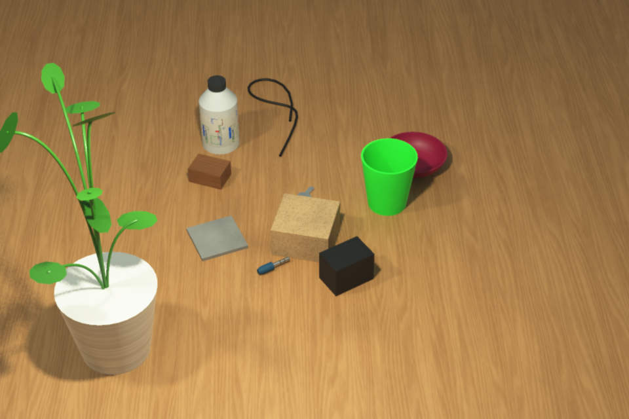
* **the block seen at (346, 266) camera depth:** 1.73 m.
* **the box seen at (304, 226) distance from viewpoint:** 1.79 m.
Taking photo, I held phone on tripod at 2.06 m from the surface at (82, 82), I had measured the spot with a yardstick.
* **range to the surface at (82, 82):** 2.06 m.
